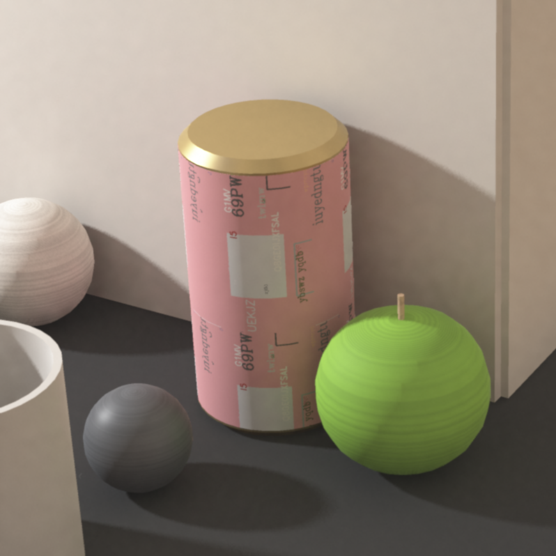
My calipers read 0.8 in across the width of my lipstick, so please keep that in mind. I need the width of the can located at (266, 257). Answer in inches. 2.6 in
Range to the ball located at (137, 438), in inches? 28.6 in
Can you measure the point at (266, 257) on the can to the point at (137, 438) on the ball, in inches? 3.3 in
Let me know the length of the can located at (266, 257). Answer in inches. 5.3 in
